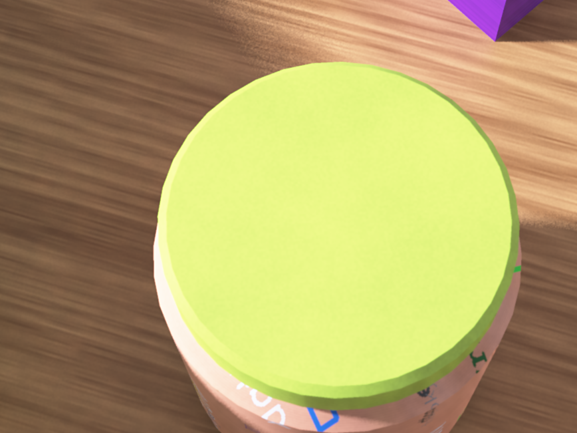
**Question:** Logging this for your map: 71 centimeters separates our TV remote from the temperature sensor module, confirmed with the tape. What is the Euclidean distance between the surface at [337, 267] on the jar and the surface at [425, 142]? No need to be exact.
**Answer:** 3 centimeters

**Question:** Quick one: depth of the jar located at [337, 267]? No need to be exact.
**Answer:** 24 centimeters

